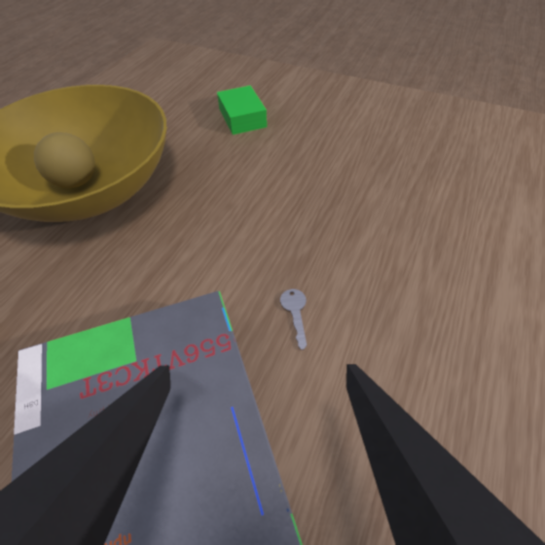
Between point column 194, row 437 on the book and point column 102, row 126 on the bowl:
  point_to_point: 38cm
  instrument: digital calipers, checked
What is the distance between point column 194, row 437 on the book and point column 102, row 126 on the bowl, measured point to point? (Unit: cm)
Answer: 38cm
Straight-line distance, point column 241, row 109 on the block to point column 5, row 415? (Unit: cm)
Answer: 38.9cm
